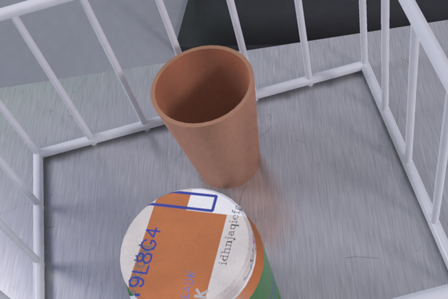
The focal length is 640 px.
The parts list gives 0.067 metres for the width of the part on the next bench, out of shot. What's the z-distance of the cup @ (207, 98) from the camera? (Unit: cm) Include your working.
Real span ≈ 10.6 cm
Endpoints: (180, 53), (258, 167)
Apparent span = √((258 - 180)² + (167 - 53)²) = 138 px
Depth = focal length × real span / apparent span = 640 × 10.6 / 138 = 49.2 cm
